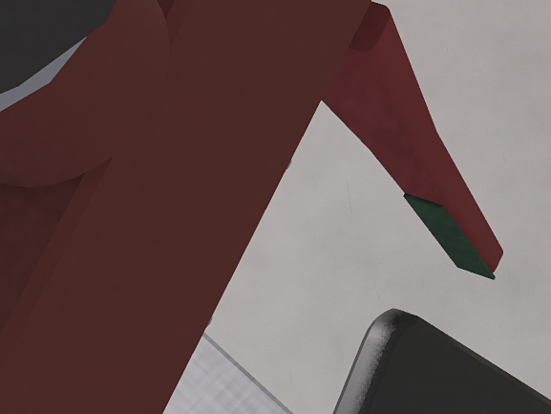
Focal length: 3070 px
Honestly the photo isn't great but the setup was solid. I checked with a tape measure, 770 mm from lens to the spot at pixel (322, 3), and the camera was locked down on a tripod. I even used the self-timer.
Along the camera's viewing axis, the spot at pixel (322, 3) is 770 mm out.
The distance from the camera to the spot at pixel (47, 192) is 707 mm.
